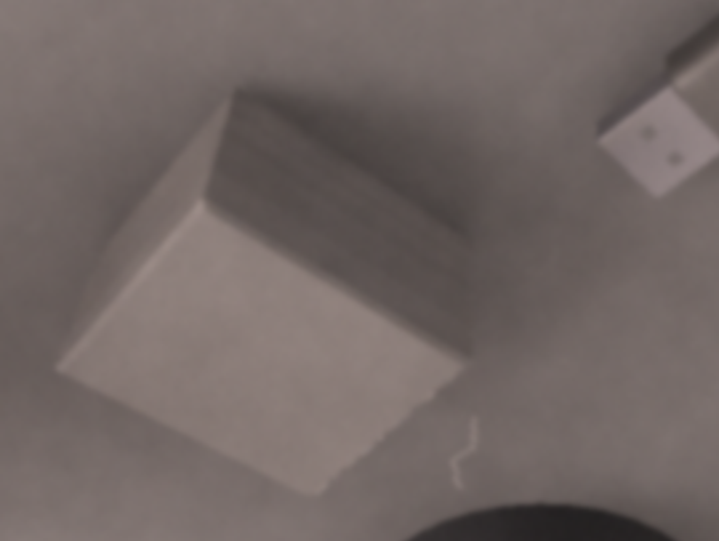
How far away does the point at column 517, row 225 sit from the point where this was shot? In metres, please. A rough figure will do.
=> 0.17 meters
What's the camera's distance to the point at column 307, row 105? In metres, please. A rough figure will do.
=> 0.16 meters
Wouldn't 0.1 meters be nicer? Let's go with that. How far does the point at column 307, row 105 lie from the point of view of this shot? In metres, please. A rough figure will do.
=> 0.16 meters
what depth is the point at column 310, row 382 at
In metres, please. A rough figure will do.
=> 0.15 meters
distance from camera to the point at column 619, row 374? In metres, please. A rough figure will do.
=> 0.18 meters
